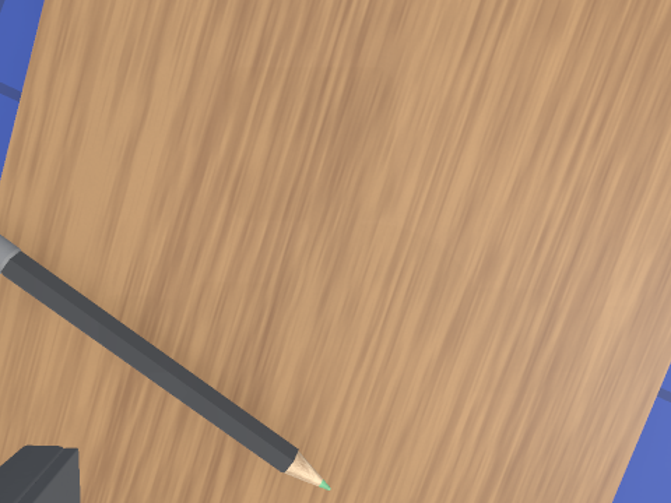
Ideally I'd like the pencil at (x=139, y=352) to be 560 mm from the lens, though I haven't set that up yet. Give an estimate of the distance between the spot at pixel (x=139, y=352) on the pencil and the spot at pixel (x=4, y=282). Around 47 mm
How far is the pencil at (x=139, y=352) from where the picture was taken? Around 188 mm
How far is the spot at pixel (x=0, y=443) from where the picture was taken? Around 200 mm
